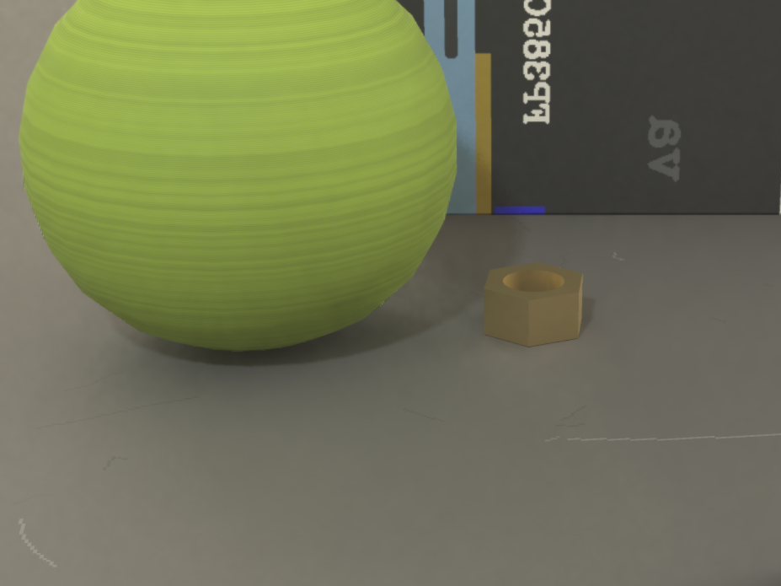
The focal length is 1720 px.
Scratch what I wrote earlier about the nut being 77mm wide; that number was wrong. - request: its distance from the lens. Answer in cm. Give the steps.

Real span ≈ 2.0 cm
Endpoints: (484, 304), (581, 304)
Span in pixels = 581 − 484 = 97 px
Distance = focal length × real span ÷ span in pixels = 1720 × 2.0 ÷ 97 = 35.5 cm
